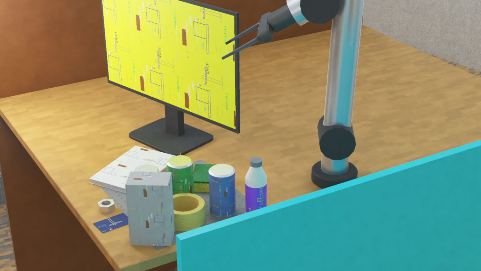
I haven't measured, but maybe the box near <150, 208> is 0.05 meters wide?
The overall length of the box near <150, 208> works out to 0.18 meters.
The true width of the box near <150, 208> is 0.11 meters.
